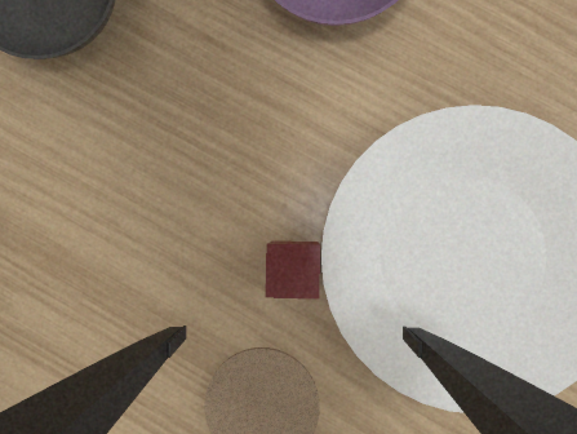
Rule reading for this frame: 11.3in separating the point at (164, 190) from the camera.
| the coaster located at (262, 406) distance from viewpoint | 10.7in. |
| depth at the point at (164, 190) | 11.3in. |
